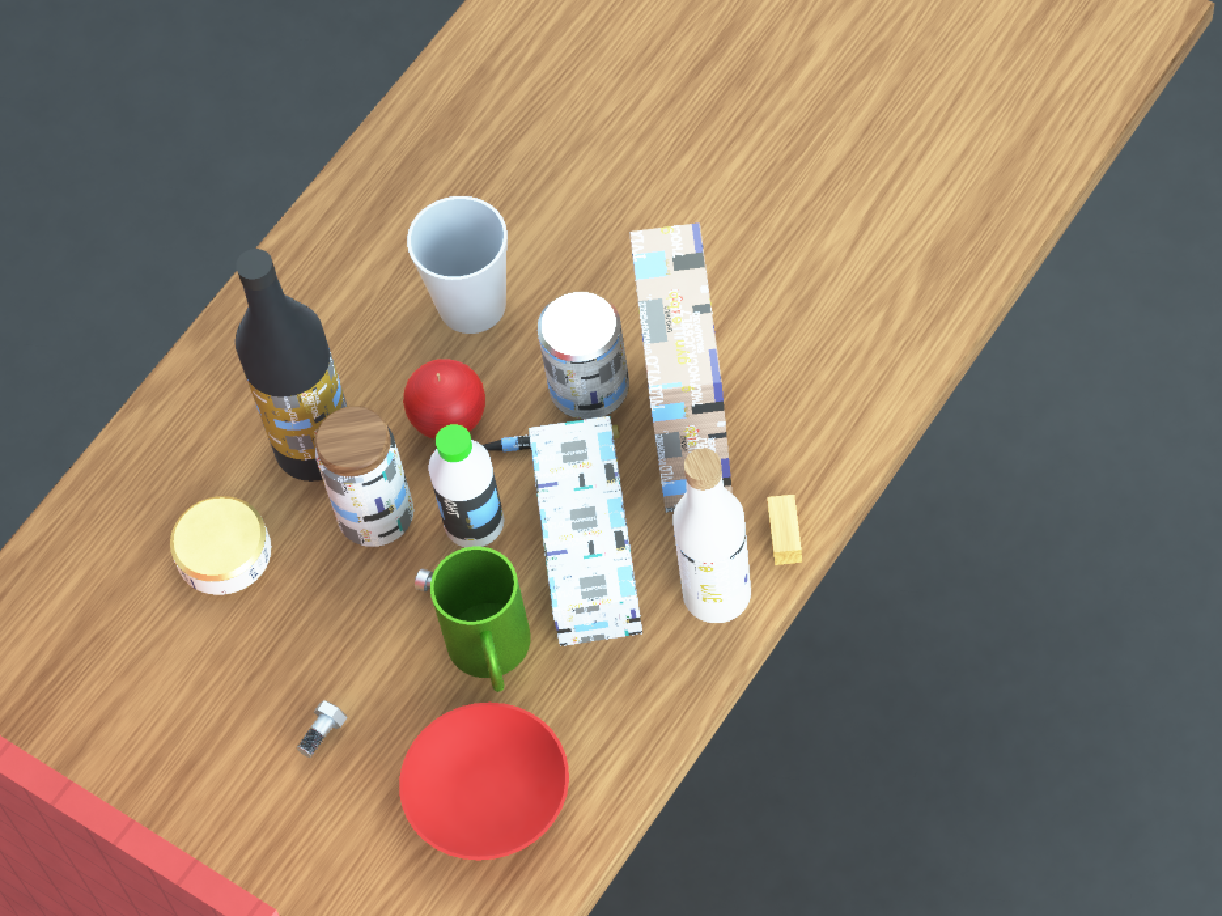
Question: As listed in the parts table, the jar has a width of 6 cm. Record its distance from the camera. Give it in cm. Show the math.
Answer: Physical size ~ 6.0 cm (your figure)
Opposite edges: (326, 488), (400, 464)
Apparent size = sqrt((400 - 326)**2 + (488 - 464)**2) = 78 px
Focal length ~ 2960 px
Distance from the camera = focal length * physical size / apparent size = 2960 * 6.0 / 78 = 227.7 cm
